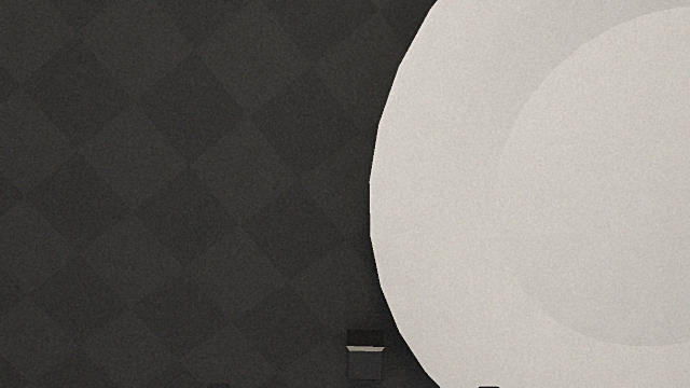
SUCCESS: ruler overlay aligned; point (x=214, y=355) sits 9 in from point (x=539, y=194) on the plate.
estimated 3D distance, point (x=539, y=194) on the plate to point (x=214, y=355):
9 in
